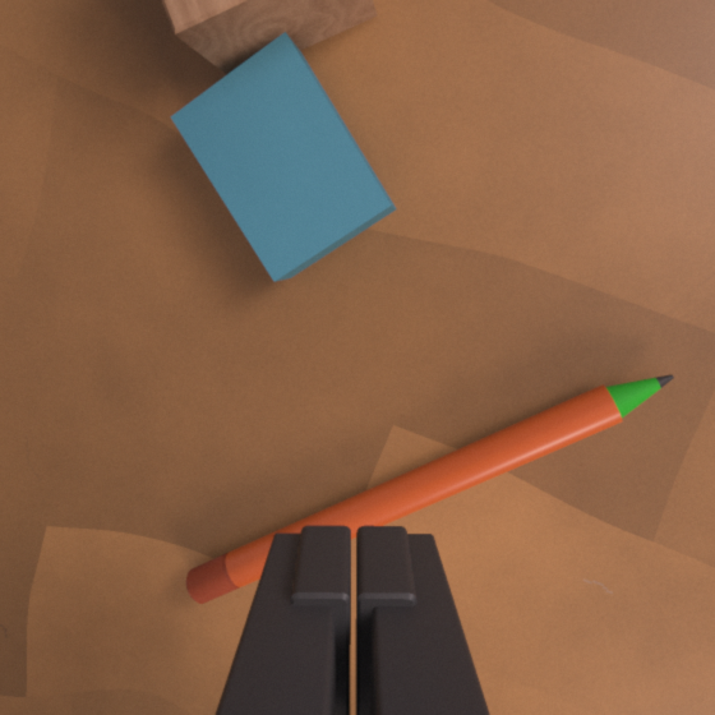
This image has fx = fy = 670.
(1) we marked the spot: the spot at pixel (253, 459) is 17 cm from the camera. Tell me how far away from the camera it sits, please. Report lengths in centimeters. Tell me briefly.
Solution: The distance from the camera to the spot at pixel (253, 459) is 17 cm.
